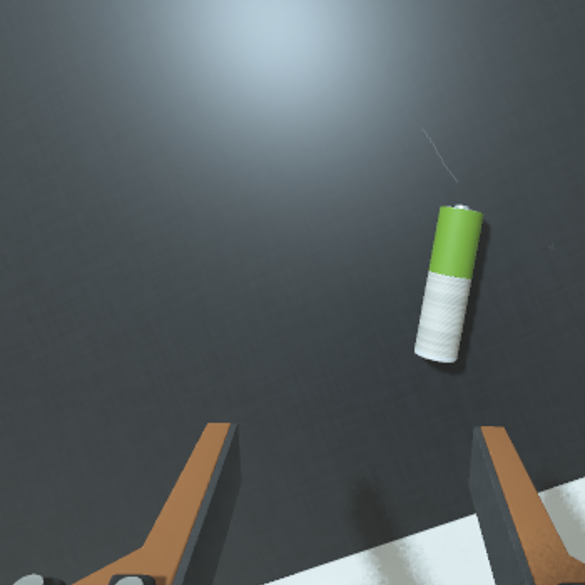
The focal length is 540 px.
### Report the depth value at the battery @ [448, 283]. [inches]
Approx. 6.6 inches.

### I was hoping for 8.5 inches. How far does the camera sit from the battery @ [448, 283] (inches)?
Approx. 6.6 inches.

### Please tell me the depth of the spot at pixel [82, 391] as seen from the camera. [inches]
Approx. 8.8 inches.

